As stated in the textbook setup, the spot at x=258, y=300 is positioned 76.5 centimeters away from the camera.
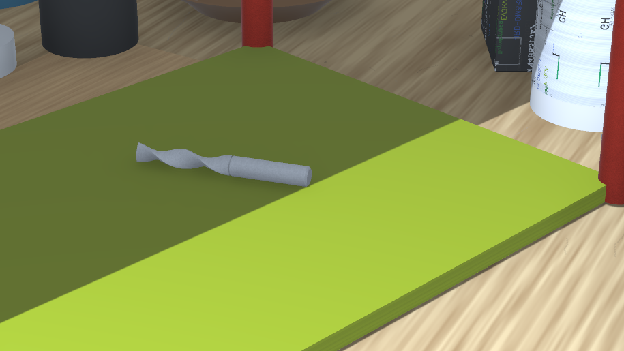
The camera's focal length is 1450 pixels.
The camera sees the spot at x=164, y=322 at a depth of 74.6 centimeters.
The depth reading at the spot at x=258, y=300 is 76.5 centimeters.
